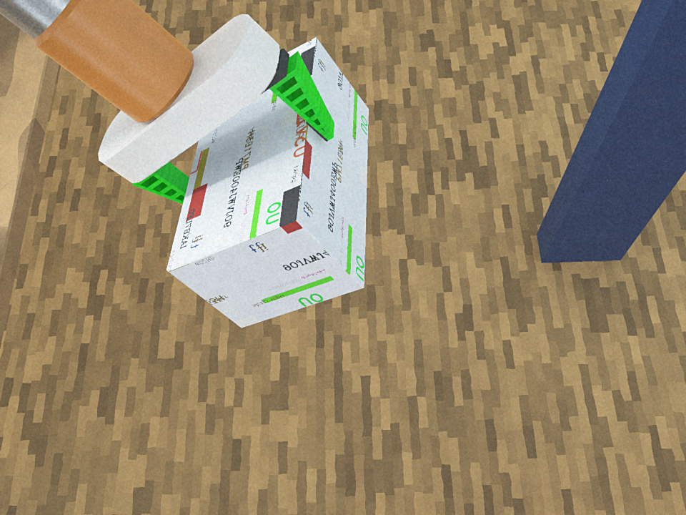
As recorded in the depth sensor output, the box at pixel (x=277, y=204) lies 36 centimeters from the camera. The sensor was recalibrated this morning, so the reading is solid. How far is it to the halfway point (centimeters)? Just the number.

18

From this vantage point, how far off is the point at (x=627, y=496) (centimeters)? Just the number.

140.7

